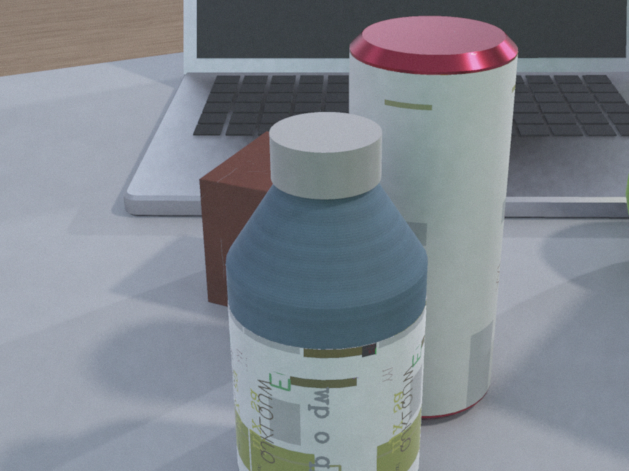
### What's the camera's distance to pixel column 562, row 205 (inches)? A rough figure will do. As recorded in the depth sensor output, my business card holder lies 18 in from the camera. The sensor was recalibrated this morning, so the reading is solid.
It's roughly 19 in from the lens.

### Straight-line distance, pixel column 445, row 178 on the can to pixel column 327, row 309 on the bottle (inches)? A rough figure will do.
Around 3 in, point to point.

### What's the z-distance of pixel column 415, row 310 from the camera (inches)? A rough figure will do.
11 in from the camera.

